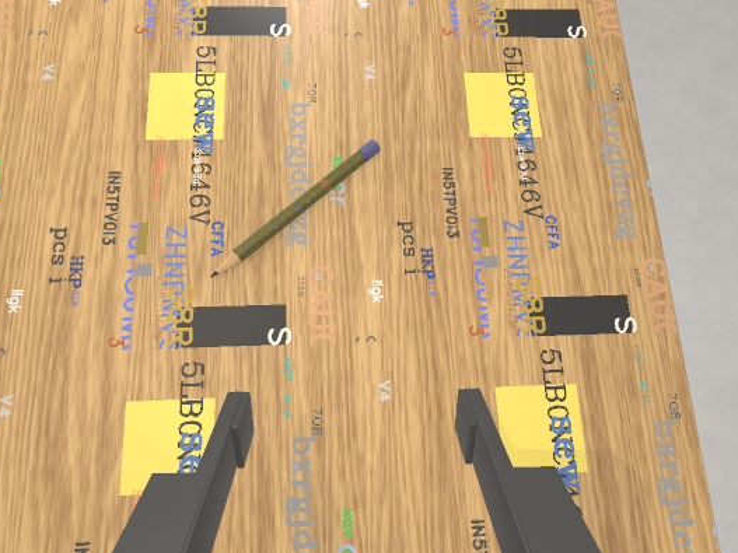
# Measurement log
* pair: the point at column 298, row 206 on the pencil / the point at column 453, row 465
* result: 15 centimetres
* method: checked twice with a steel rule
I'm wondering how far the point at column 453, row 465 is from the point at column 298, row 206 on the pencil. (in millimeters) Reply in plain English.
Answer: According to the information above, 150 millimetres.
